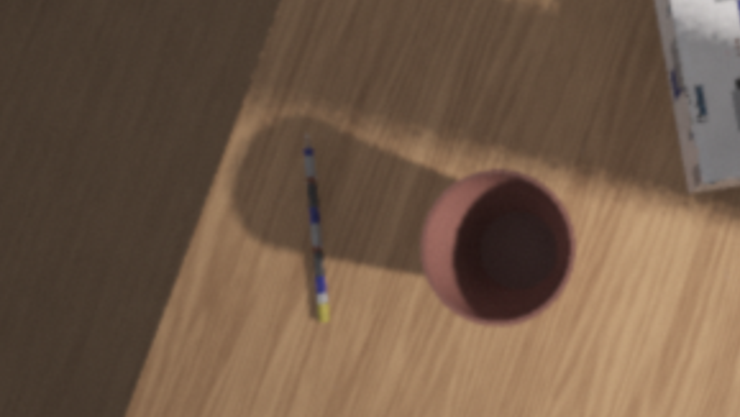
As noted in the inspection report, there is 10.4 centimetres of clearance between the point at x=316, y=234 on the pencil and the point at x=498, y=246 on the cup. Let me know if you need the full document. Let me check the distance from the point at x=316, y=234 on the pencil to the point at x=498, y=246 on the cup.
10.4 centimetres.
